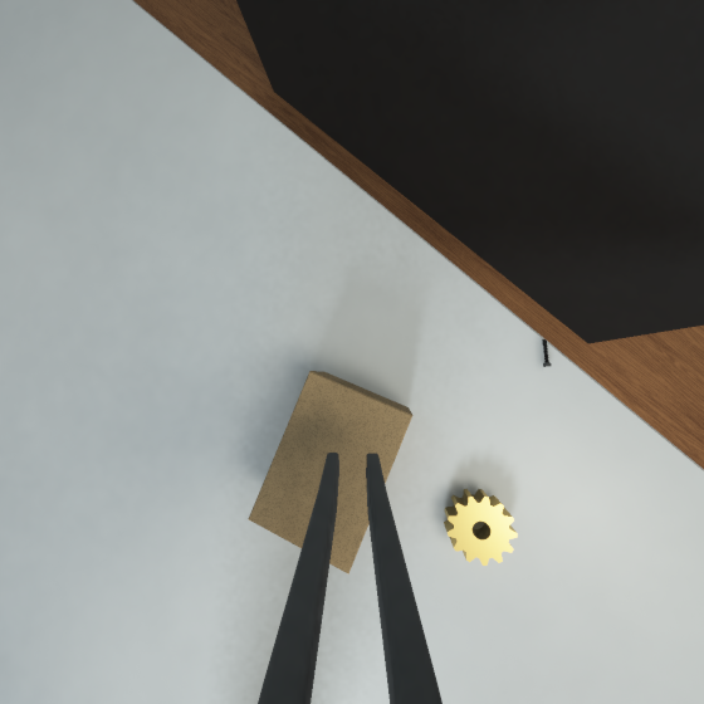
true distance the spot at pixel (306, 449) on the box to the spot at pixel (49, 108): 431 mm.
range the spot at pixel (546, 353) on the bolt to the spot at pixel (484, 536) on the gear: 133 mm.
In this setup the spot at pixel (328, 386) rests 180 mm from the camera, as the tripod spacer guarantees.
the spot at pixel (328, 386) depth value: 180 mm.
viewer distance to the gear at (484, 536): 191 mm.
